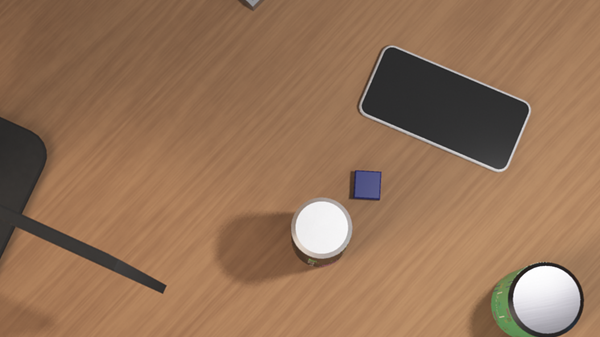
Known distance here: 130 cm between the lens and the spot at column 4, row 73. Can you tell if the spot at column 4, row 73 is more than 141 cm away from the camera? No
